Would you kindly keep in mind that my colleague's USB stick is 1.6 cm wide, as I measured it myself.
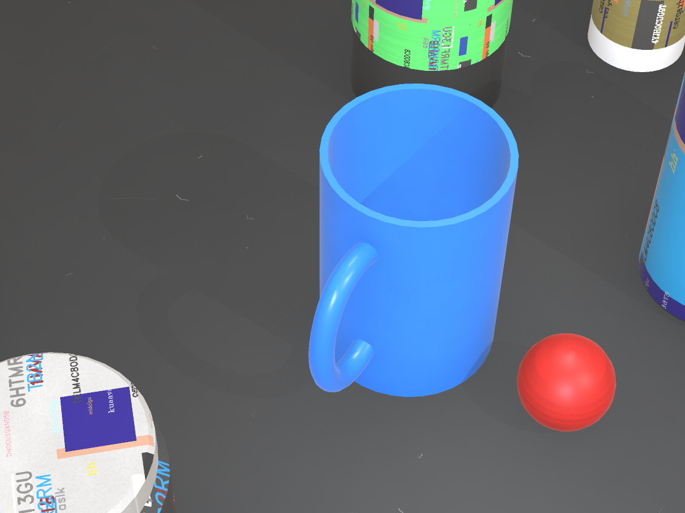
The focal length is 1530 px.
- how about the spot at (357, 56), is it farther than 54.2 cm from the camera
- Yep
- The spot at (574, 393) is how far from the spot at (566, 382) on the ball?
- 0.5 cm
